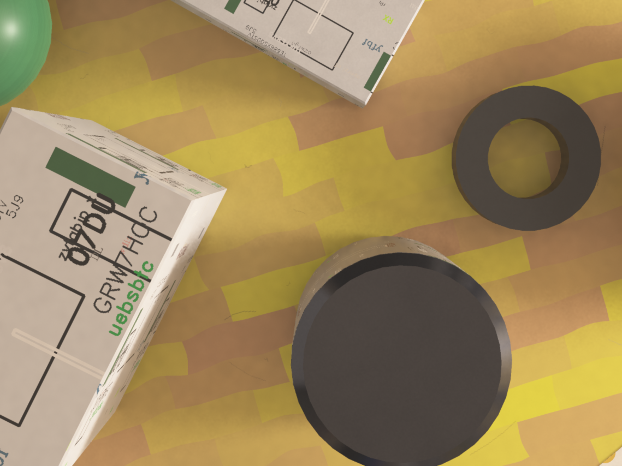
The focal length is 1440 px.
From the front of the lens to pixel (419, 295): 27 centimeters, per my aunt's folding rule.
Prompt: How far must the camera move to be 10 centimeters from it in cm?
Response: 17 centimeters

